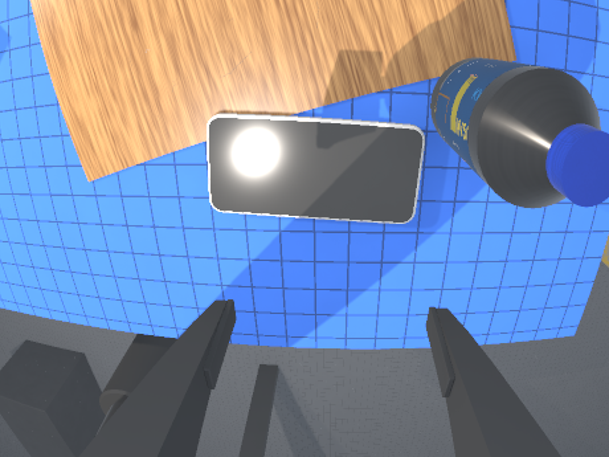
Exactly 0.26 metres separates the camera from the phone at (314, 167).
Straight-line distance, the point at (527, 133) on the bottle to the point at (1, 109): 0.373 metres.
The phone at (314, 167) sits 0.26 metres from the camera.
